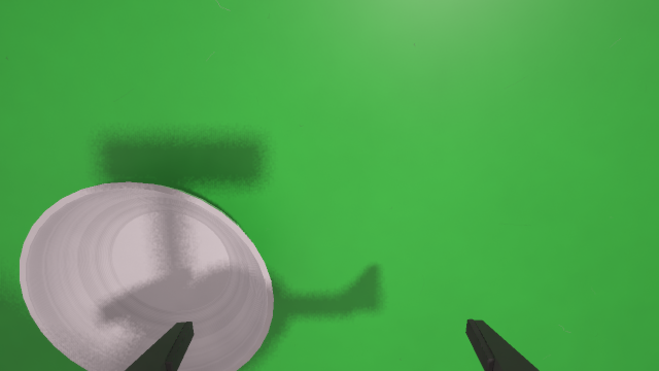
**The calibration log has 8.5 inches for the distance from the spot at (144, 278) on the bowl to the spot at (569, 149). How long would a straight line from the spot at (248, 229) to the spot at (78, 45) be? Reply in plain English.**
I get 4.2 inches.

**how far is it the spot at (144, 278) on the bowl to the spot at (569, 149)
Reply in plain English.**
I get 8.5 inches.

